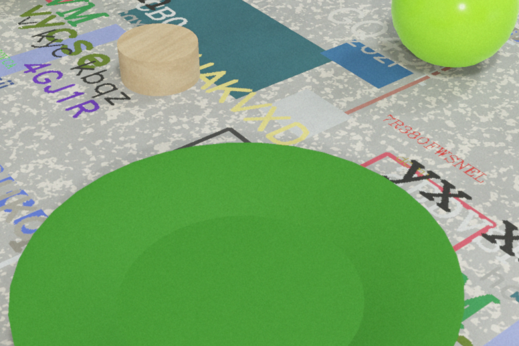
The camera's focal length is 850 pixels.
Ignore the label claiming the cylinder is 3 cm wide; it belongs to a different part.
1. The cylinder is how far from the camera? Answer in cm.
~43.7 cm.
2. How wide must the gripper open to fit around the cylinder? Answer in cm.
~4.1 cm.
